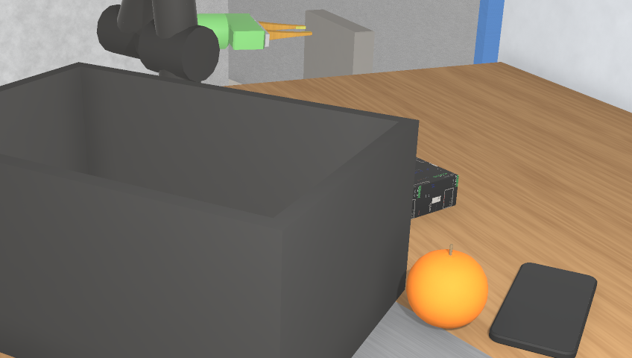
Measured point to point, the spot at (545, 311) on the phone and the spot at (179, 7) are 57 centimeters apart.
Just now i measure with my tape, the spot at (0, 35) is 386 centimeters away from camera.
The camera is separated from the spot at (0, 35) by 386 centimeters.
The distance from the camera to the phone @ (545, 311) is 70 centimeters.
